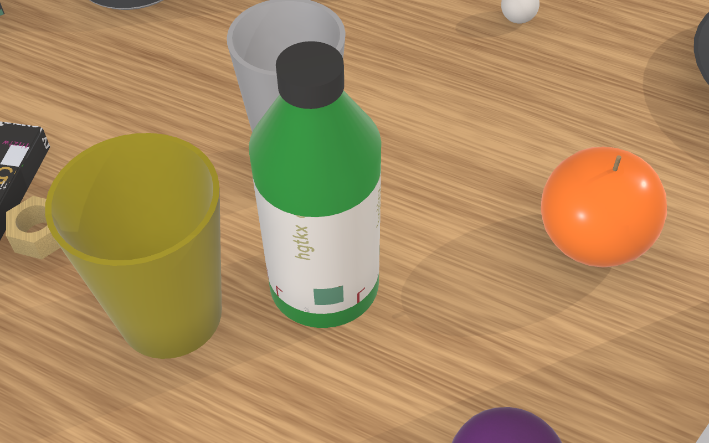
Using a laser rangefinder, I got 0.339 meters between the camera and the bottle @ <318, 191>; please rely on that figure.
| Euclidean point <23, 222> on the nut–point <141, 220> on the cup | 0.082 meters |
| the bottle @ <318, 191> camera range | 0.339 meters |
